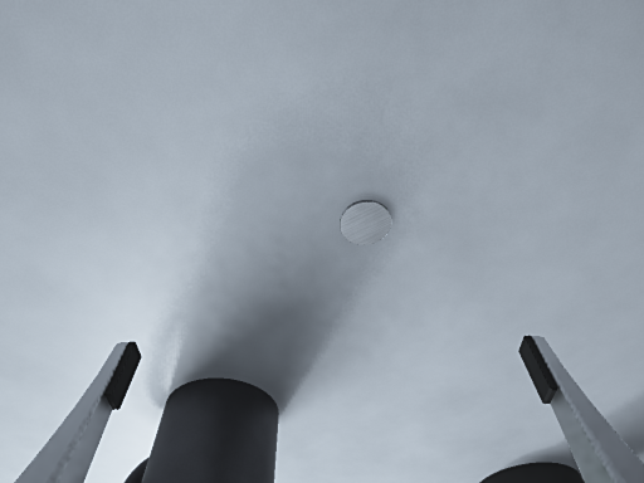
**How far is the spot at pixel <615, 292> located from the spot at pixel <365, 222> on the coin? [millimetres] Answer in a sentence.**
Between the spot at pixel <365, 222> on the coin and the spot at pixel <615, 292>, the distance is 148 mm.

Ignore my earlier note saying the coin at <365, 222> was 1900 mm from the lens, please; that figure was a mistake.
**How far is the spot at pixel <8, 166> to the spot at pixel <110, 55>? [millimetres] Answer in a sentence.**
In the real scene, the spot at pixel <8, 166> and the spot at pixel <110, 55> are separated by 71 mm, point to point.

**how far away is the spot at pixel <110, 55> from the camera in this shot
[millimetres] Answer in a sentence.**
In camera coordinates, the spot at pixel <110, 55> has a depth of 158 mm.

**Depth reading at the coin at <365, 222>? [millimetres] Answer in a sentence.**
Relative to the camera, the coin at <365, 222> sits at a depth of 201 mm.

